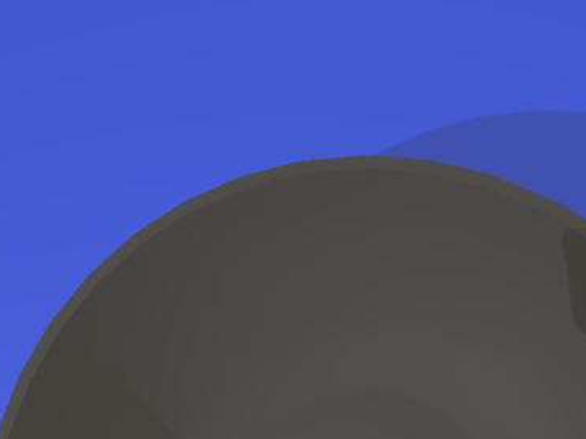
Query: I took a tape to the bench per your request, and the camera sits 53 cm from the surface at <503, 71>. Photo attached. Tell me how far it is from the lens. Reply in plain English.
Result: You said it's 53 cm.
